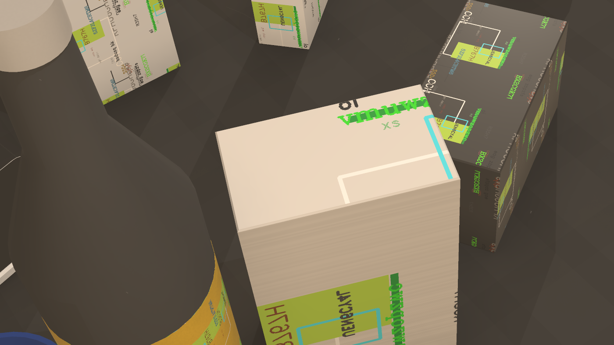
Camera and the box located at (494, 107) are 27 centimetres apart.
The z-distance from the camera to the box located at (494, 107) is 27 centimetres.
